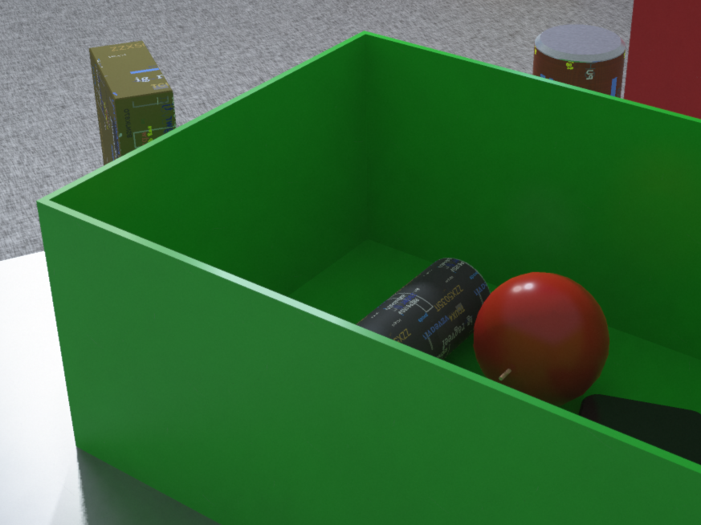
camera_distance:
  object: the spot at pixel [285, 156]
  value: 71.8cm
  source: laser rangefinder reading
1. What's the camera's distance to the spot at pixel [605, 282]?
72cm
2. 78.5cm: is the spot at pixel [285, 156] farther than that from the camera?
No
